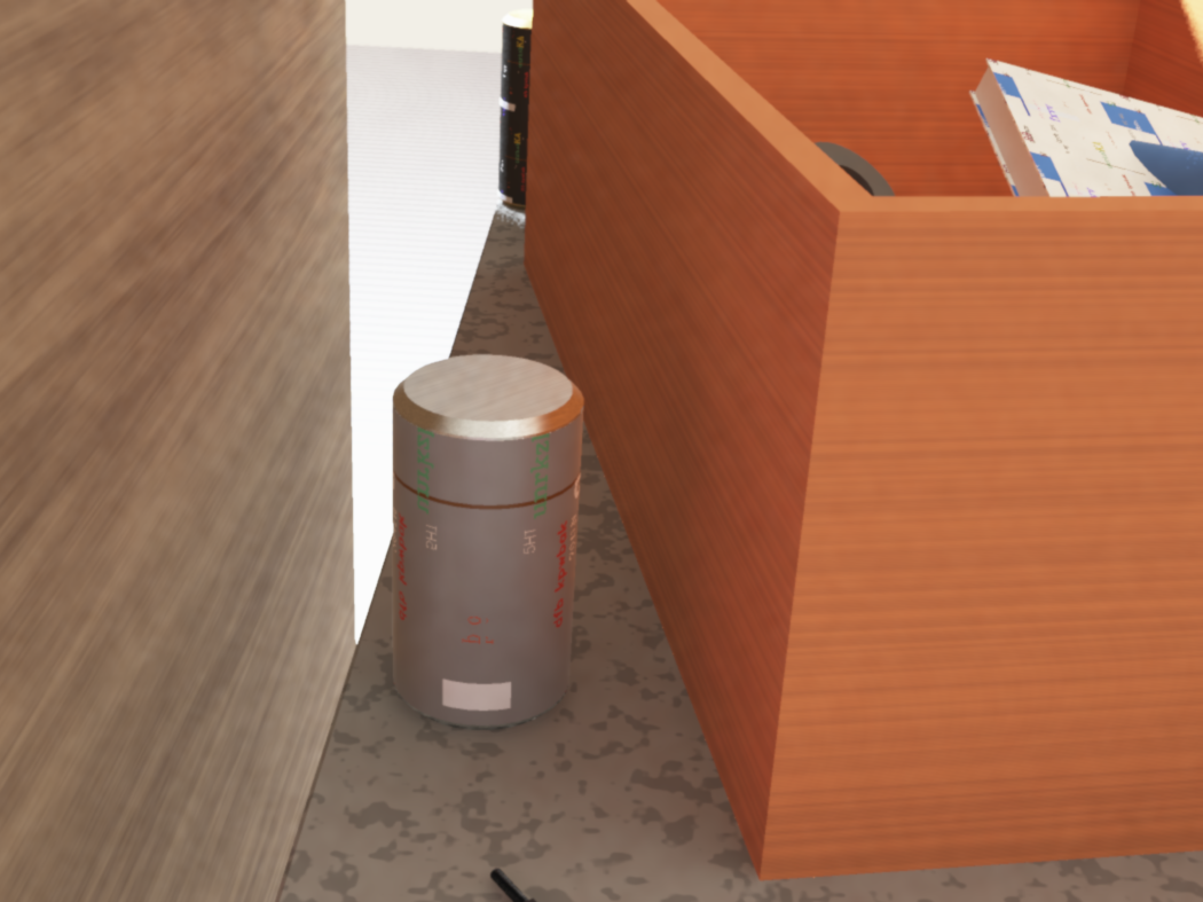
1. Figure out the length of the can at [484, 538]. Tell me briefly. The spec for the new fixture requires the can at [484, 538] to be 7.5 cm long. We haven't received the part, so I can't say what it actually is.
Approximately 13.3 cm.
